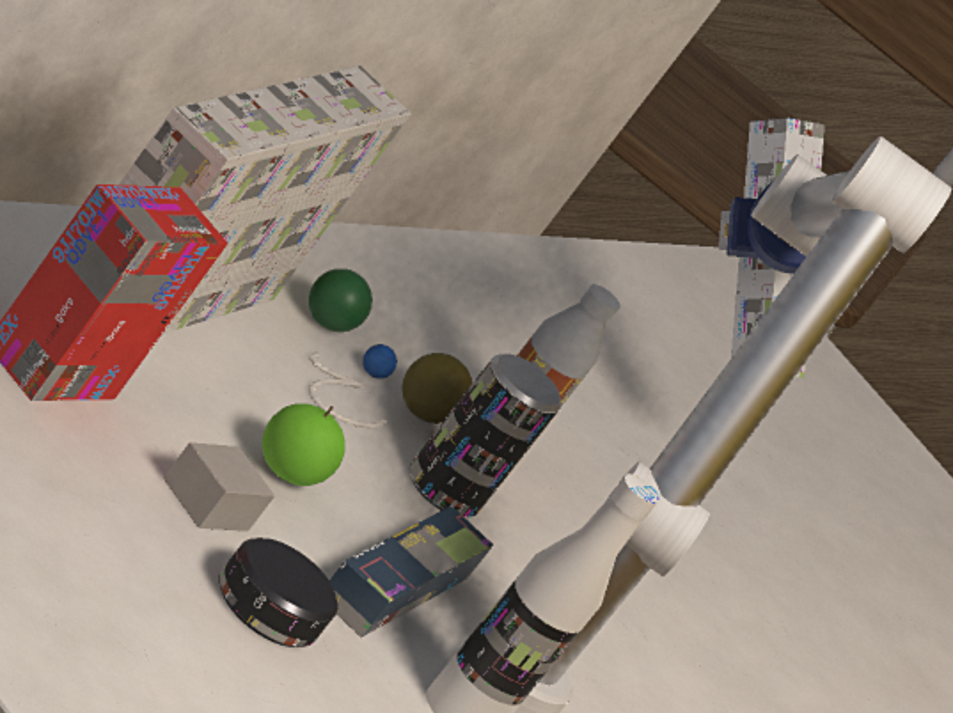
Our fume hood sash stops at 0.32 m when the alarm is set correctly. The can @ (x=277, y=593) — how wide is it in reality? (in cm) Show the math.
Distance ≈ 345.1 cm
Endpoints: (233, 557), (324, 628)
Size in pixels = √((324 - 233)² + (628 - 557)²) = 115 px
Focal length ≈ 4810 px
Actual size = distance · size in pixels / focal length = 345.1 · 115 / 4810 = 8.3 cm
